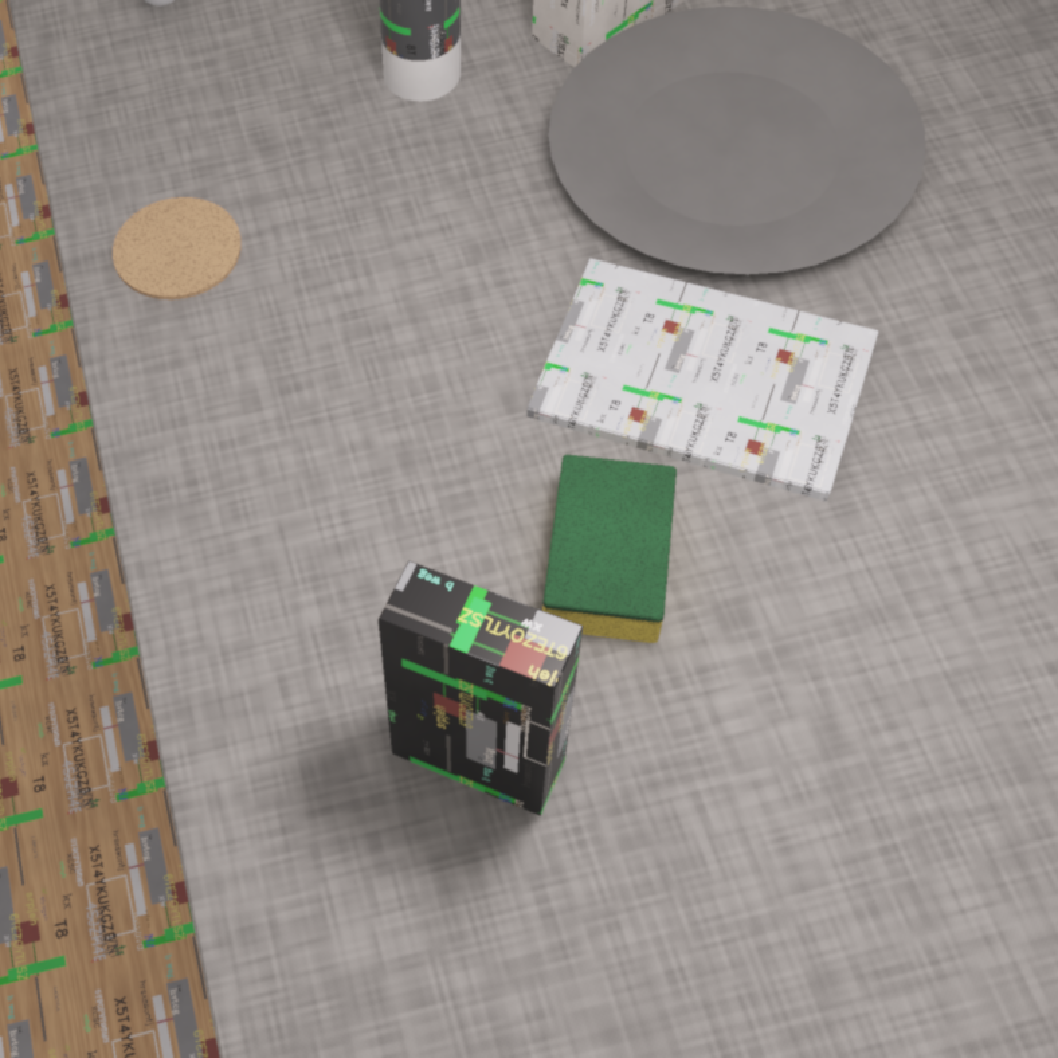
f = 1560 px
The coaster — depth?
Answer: around 114.2 centimeters
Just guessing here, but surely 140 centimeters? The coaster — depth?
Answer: around 114.2 centimeters
